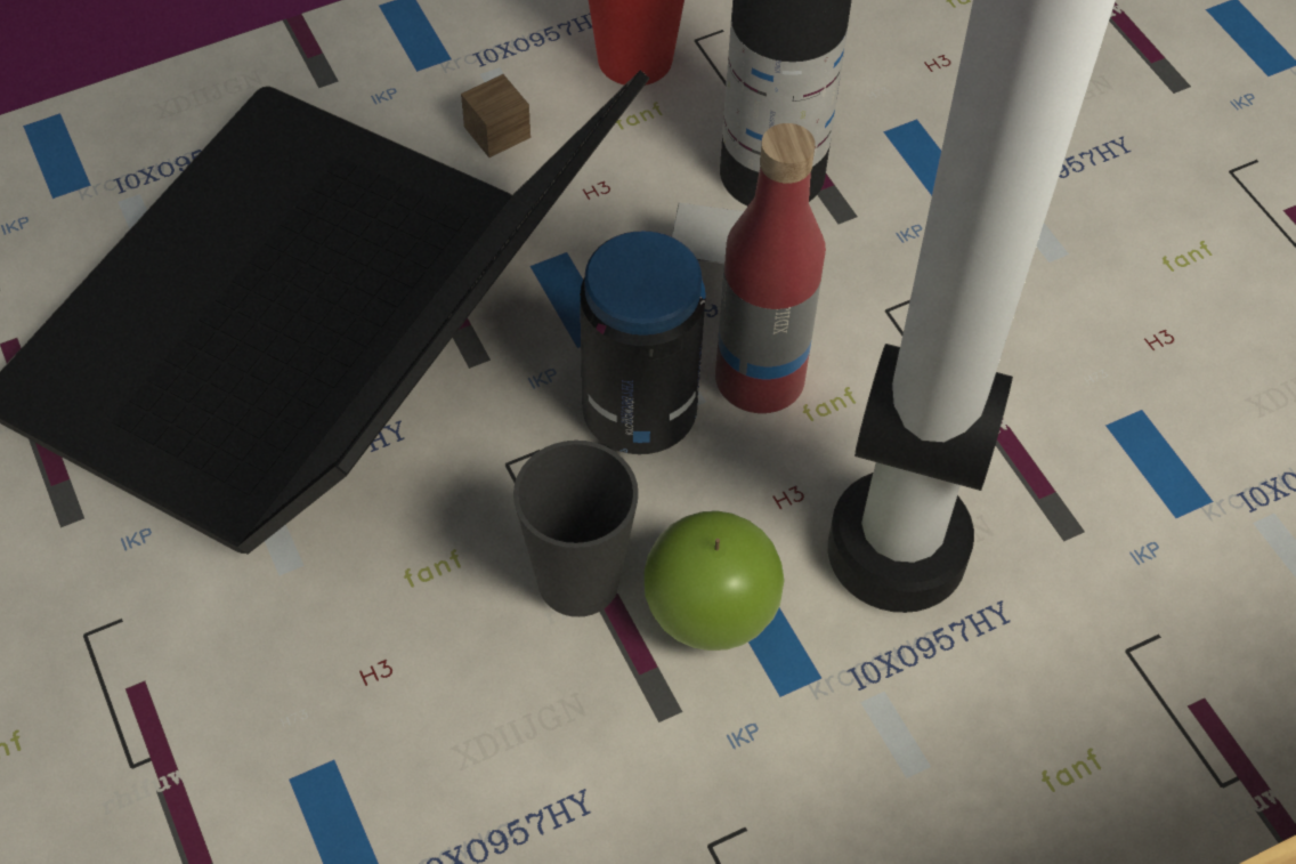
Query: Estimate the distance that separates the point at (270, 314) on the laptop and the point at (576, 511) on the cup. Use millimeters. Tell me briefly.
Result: Estimated: 271 millimeters.
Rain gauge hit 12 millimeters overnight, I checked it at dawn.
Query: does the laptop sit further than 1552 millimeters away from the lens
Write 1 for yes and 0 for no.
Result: 0
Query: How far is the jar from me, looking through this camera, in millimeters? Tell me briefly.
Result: Around 1088 millimeters.
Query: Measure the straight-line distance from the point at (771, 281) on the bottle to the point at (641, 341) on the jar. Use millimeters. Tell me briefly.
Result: Roughly 86 millimeters.
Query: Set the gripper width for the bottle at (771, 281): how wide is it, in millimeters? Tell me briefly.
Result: Roughly 59 millimeters.
